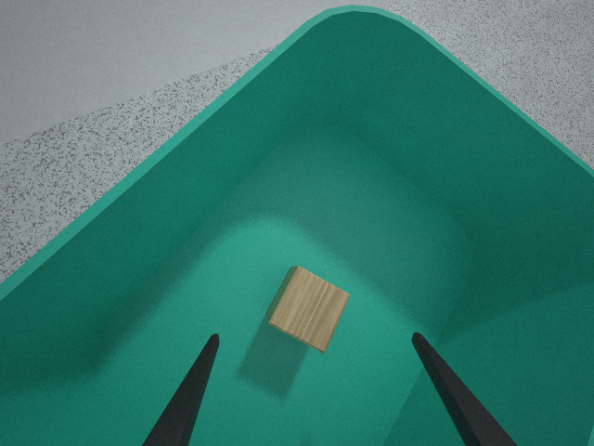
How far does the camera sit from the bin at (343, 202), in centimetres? 16 centimetres
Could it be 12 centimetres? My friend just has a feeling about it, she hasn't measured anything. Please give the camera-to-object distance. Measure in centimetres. 16 centimetres
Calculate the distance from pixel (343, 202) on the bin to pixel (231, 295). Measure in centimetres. 9.2 centimetres
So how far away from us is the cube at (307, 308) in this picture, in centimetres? 11.3 centimetres
